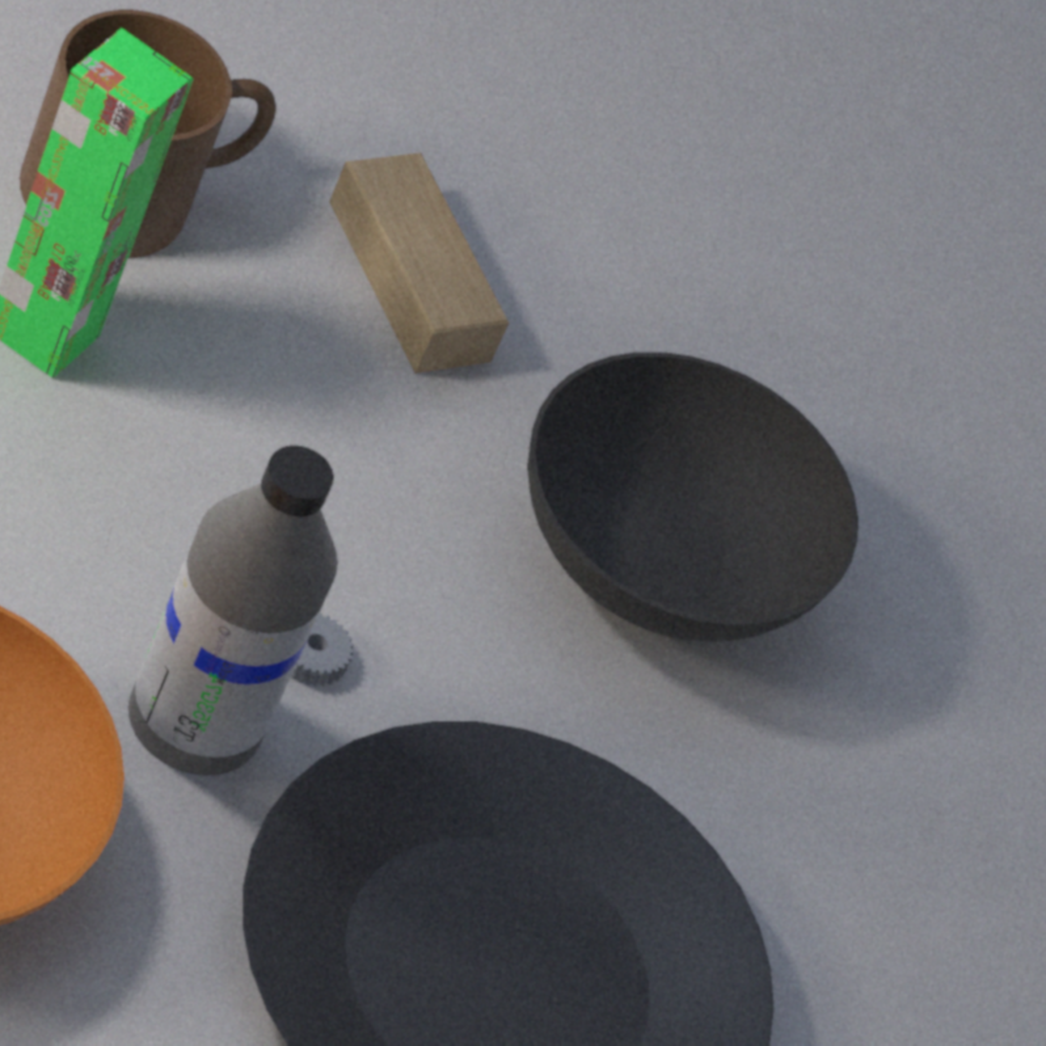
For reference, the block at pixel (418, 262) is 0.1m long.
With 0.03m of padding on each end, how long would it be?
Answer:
0.16m.
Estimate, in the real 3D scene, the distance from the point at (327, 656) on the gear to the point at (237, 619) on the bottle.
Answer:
0.12m.
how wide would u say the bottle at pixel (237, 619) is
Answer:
0.05m.
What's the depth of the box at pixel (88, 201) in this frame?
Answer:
1.79m.
